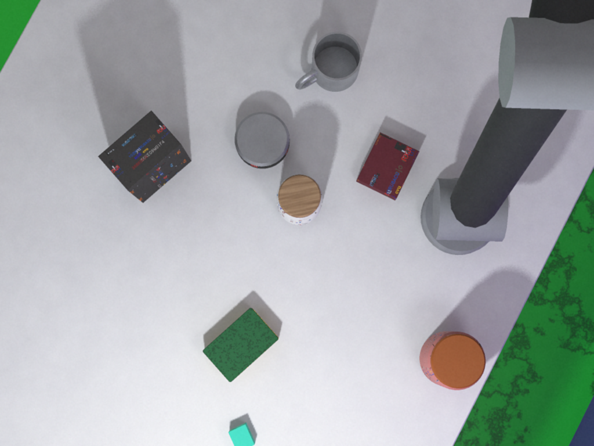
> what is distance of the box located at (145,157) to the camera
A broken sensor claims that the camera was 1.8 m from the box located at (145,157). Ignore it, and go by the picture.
roughly 1.6 m
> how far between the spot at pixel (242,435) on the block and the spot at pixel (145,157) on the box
roughly 0.44 m
